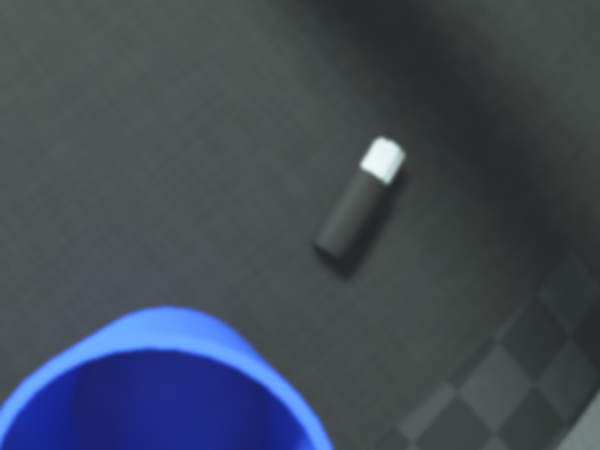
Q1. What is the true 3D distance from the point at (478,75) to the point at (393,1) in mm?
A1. My estimate is 50 millimeters.

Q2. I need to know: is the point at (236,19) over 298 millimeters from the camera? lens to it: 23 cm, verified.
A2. No

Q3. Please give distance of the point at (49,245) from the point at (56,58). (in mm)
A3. Straight line: 77 millimeters.

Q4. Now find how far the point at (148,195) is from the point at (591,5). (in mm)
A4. Straight line: 245 millimeters.

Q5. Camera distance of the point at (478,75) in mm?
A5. The camera is 250 millimeters from the point at (478,75).

